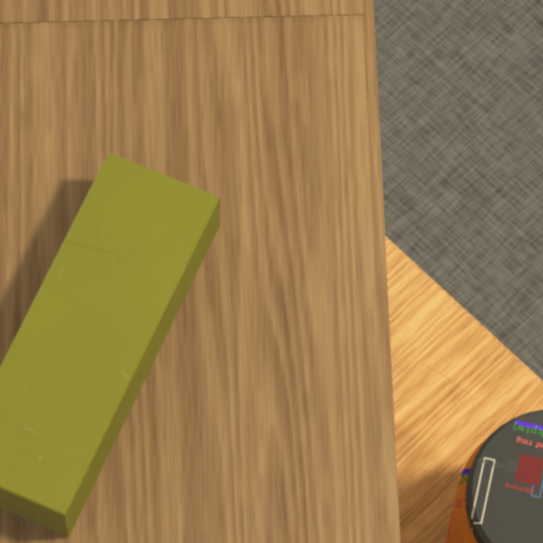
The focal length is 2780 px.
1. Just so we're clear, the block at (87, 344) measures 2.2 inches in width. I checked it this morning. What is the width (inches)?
2.2
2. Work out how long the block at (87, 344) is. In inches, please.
6.2
